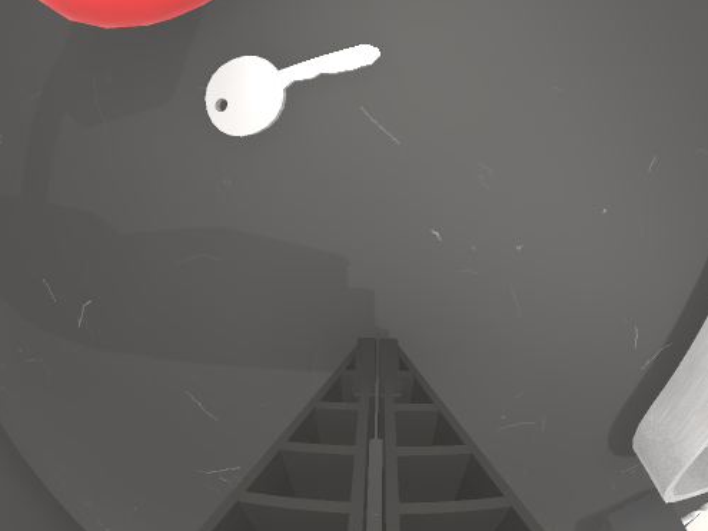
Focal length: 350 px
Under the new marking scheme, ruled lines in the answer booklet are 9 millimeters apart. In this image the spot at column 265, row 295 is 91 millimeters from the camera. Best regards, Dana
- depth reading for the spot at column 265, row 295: 91 millimeters.
